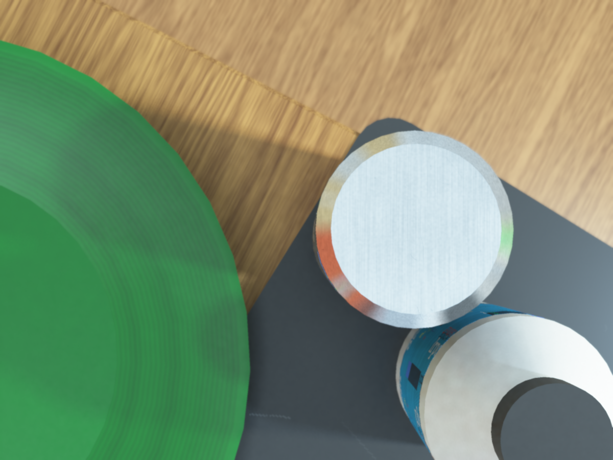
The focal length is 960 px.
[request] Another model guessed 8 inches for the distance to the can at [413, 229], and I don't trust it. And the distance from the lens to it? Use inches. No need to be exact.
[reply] 10
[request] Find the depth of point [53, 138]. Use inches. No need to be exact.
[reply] 15
